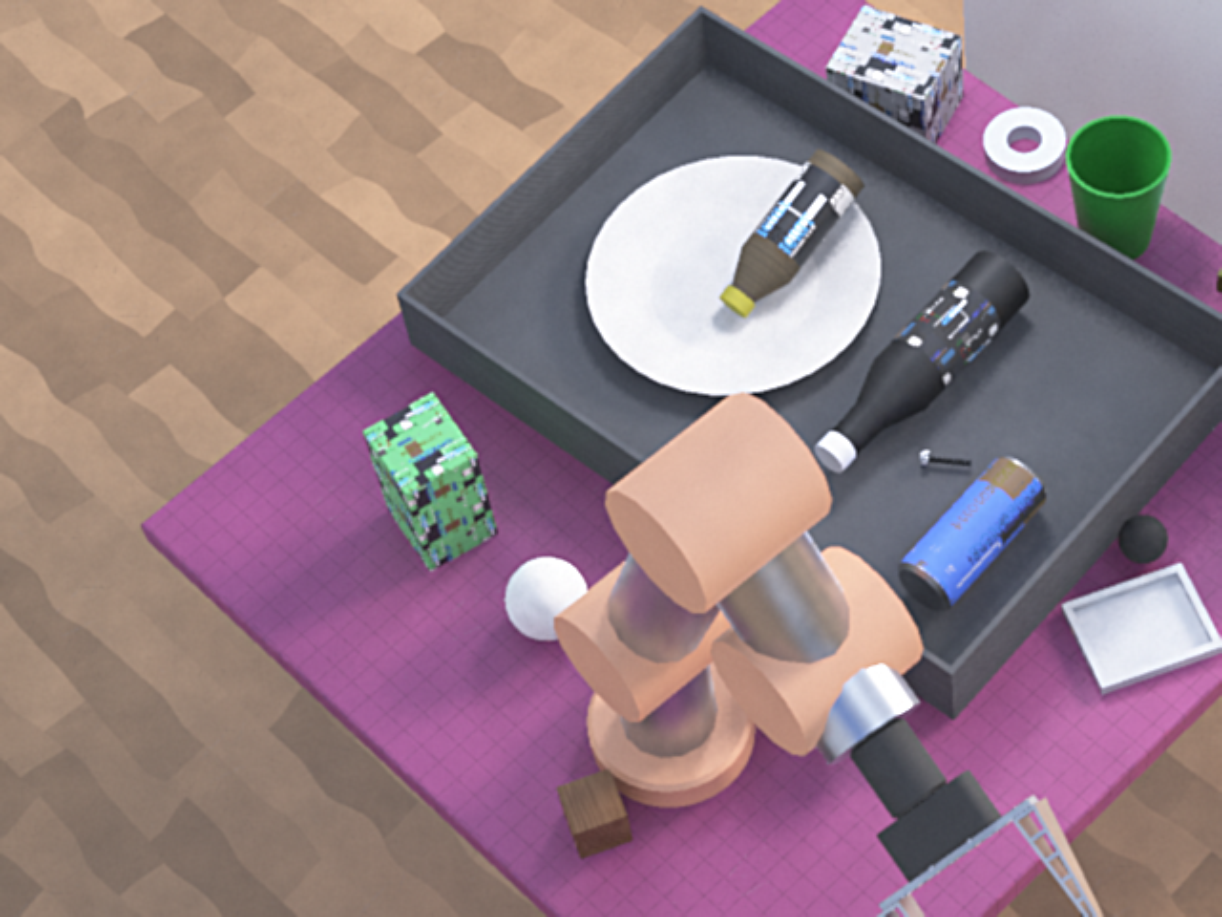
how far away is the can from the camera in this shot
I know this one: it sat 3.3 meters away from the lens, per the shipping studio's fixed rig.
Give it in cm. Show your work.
Distance = 330.0 cm, as given
There's nothing to calculate: the depth is 330.0 cm.
